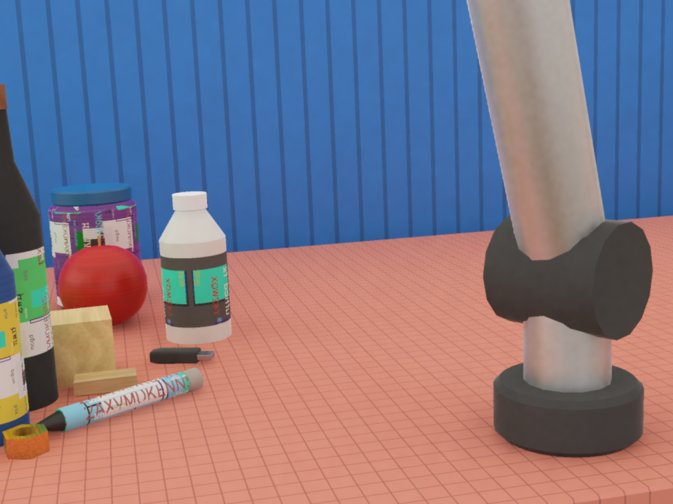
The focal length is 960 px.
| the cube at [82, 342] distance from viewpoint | 73.4 centimeters. |
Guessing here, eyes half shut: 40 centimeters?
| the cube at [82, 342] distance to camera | 73.4 centimeters. |
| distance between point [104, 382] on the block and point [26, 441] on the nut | 12.4 centimeters. |
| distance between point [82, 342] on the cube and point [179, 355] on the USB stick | 8.4 centimeters. |
